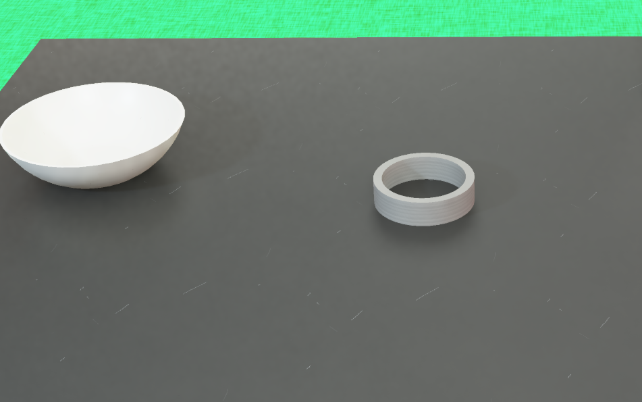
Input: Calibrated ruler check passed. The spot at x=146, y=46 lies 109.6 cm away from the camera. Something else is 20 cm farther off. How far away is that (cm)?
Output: Going by the figure you gave, it's 129.6 cm.
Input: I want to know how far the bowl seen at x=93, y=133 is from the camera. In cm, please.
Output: The bowl seen at x=93, y=133 sits 94.5 cm from the camera.
